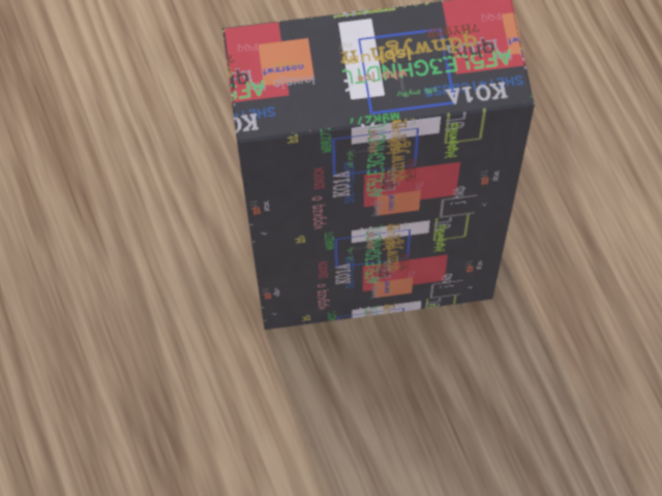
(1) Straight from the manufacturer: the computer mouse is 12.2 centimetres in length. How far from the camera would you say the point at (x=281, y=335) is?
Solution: Approx. 64.7 centimetres
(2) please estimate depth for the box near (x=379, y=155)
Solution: Approx. 51.8 centimetres
